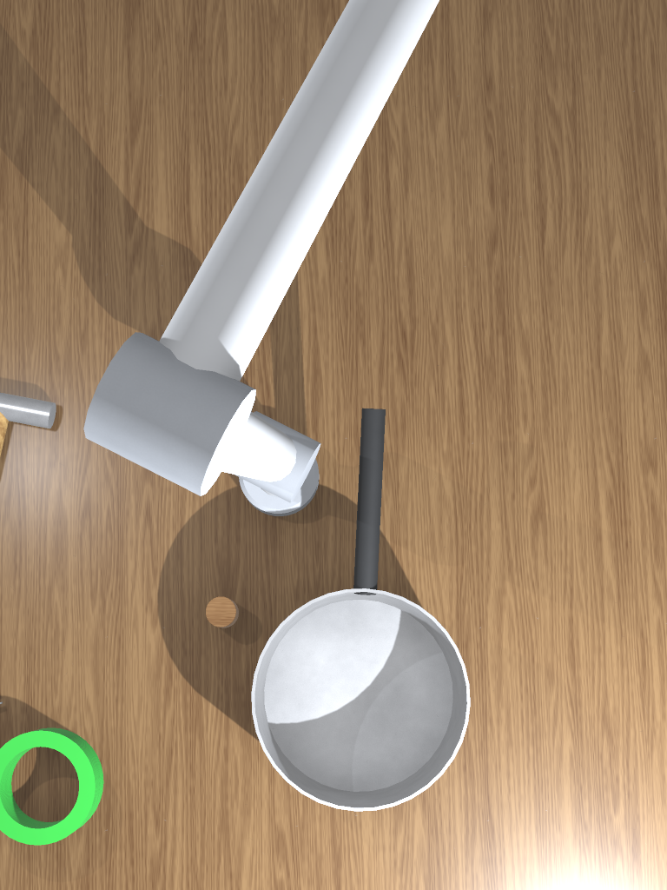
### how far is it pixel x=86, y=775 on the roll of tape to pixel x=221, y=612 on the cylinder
20 centimetres

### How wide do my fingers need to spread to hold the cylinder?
3 centimetres

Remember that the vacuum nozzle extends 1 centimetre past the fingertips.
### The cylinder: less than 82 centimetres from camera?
no

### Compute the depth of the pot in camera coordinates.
134 centimetres

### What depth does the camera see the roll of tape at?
128 centimetres

